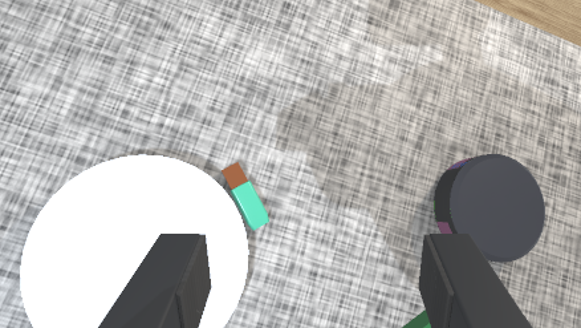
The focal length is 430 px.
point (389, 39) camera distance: 37cm
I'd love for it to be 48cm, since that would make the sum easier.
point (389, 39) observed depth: 37cm
